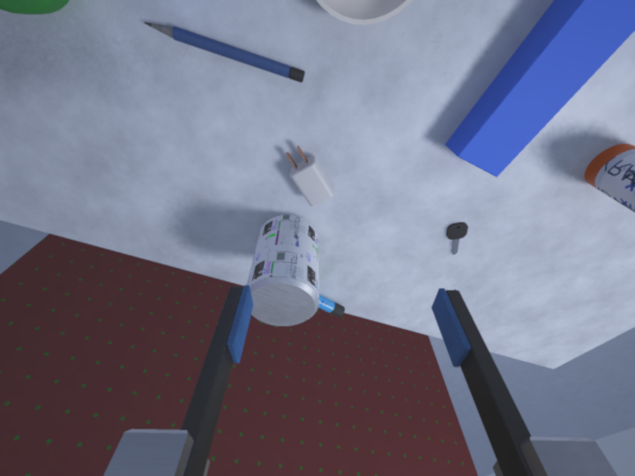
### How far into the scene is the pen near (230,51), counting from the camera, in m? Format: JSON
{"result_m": 0.229}

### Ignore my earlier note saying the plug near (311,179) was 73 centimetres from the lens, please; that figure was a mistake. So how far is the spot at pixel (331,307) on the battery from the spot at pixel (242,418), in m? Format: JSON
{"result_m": 0.332}

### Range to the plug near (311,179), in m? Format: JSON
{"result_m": 0.285}

